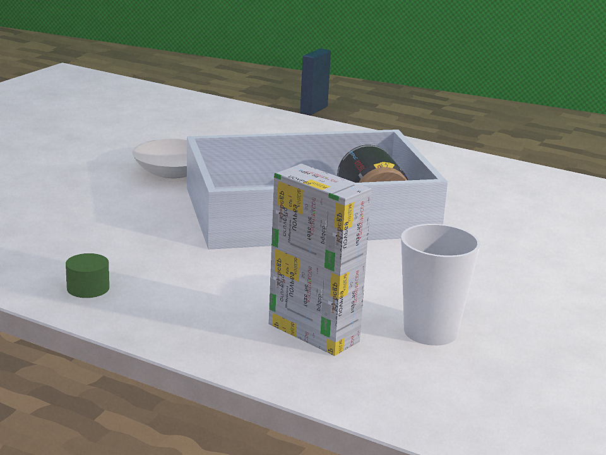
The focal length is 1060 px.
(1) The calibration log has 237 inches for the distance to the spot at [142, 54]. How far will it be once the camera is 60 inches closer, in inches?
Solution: 177 inches.
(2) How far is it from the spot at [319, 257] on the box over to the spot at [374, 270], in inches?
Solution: Approximately 11.2 inches.
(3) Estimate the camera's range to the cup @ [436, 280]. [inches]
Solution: Approximately 53.4 inches.
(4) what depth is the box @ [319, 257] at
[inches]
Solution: Approximately 52.6 inches.
